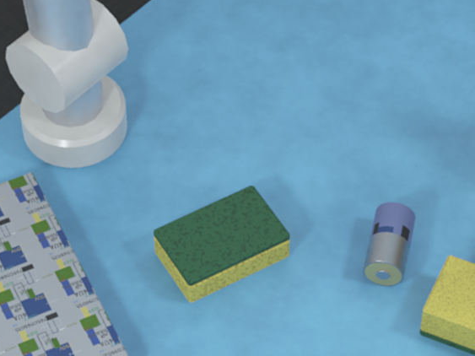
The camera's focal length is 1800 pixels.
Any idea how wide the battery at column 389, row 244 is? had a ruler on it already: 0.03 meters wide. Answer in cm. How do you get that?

Physical span = 3.0 cm, as given
Answer: 3.0 cm
